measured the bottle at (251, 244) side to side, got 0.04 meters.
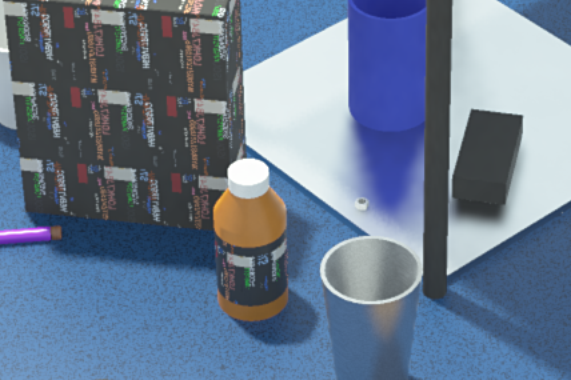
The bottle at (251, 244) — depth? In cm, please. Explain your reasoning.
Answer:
Actual span ~ 4.0 cm (from the question)
Edge pixels: (215, 241), (286, 238)
Span in pixels = sqrt((286 - 215)**2 + (241 - 238)**2) = 71 px
Focal length ~ 2470 px
Distance = focal length * actual span / span in pixels = 2470 * 4.0 / 71 = 139.2 cm
